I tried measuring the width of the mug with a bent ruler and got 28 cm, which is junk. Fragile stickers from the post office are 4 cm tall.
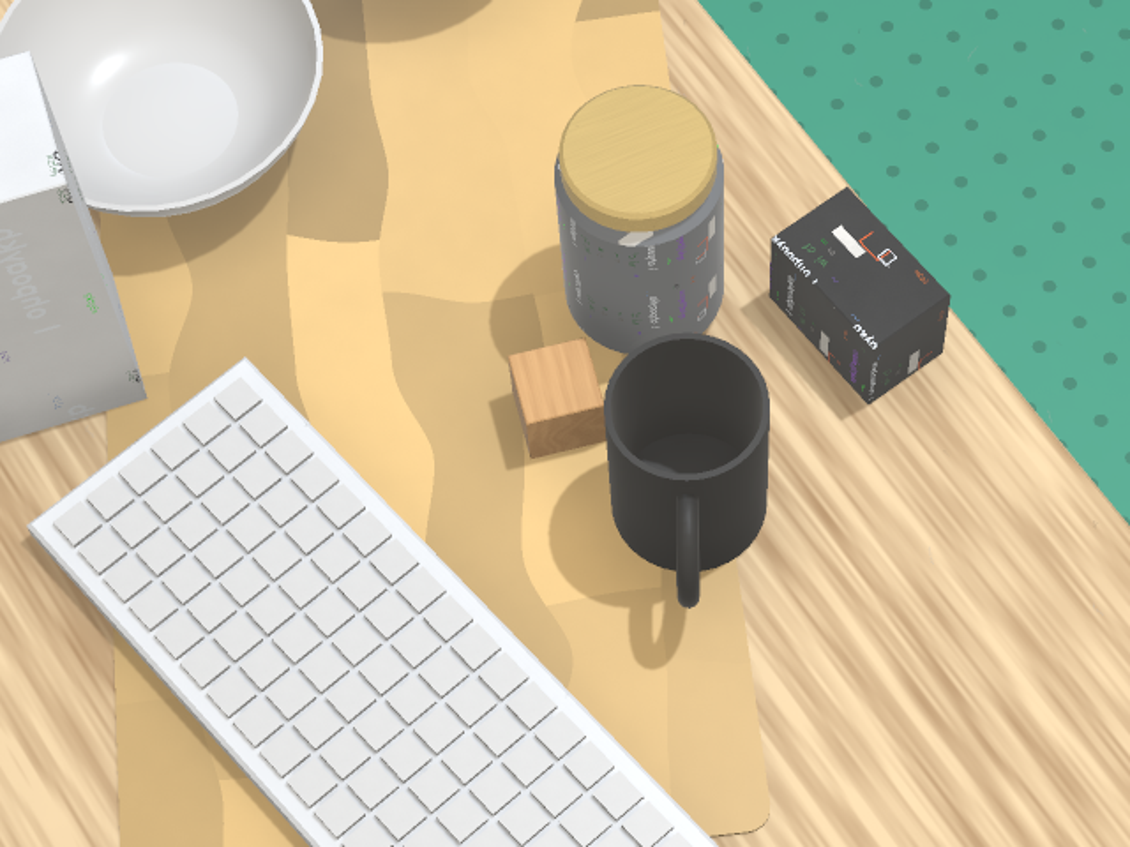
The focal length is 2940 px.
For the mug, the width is 7 cm.
